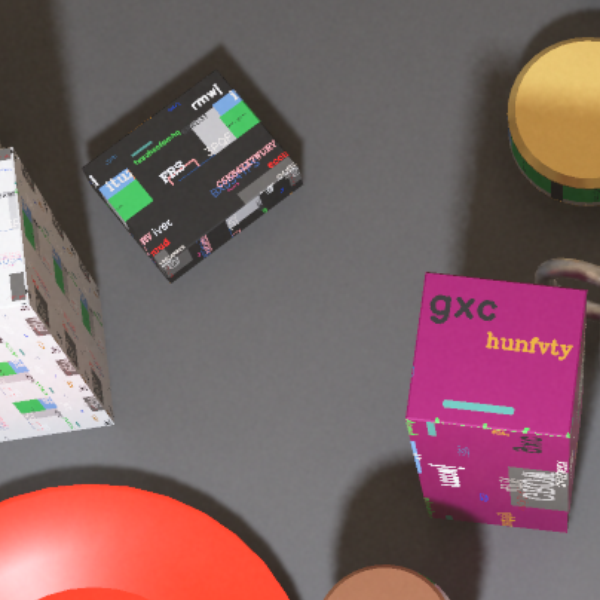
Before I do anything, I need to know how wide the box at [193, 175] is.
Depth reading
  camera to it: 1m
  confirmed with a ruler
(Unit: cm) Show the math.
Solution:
Distance: about 100.0 cm (from the question)
Endpoints: (125, 226), (262, 124)
Apparent span = sqrt((262 - 125)^2 + (226 - 124)^2) = 171 px
Focal length: about 2340 px
True span = distance * apparent span / focal length = 100.0 * 171 / 2340 = 7.3 cm
